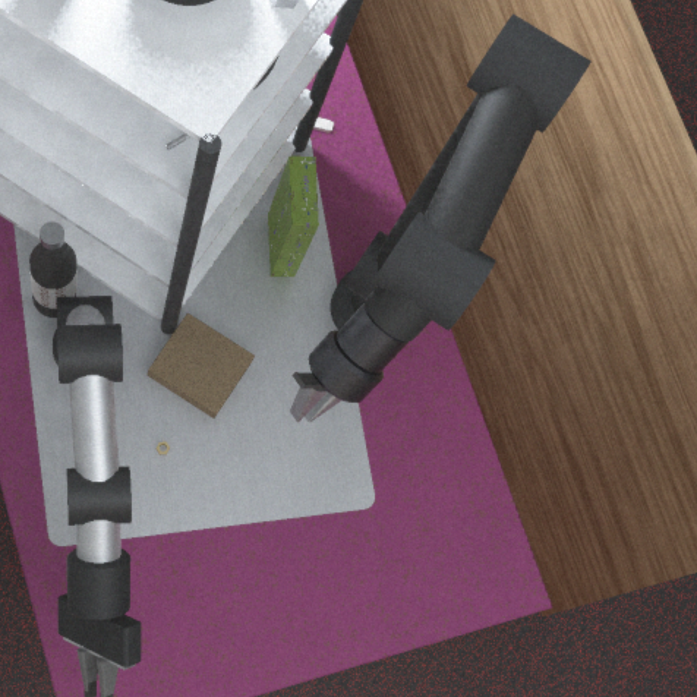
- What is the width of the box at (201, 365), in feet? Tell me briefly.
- 0.4 ft wide.
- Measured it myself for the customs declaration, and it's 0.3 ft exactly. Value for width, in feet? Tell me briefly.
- 0.3 ft
